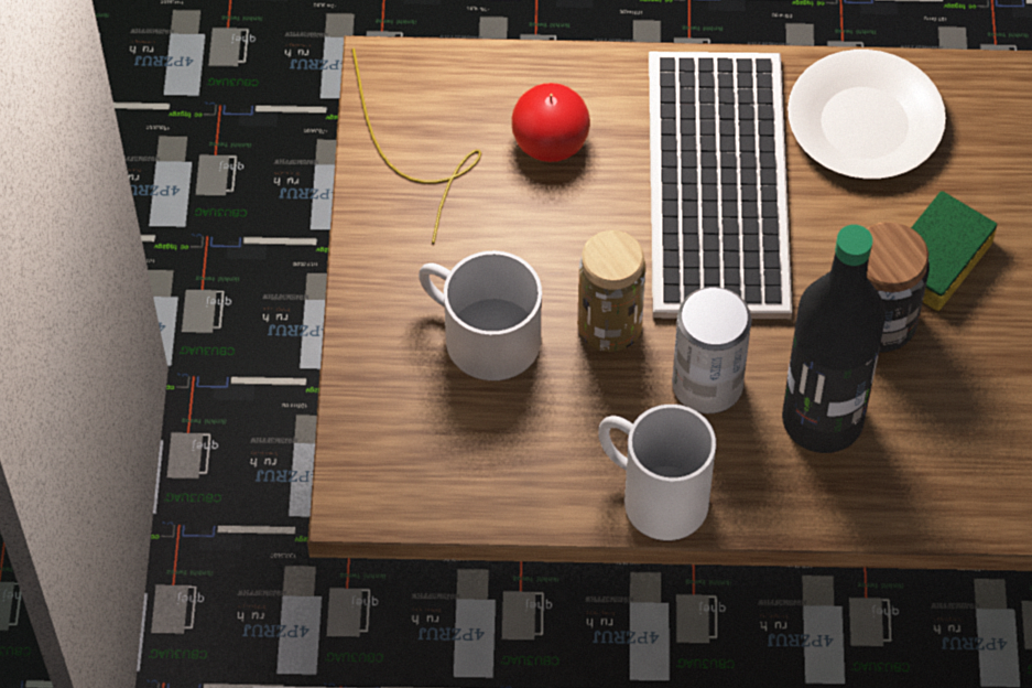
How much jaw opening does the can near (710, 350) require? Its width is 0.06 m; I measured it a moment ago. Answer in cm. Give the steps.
Actual span = 6.0 cm (from the question)
No estimate is needed, so the answer is 6.0 cm.
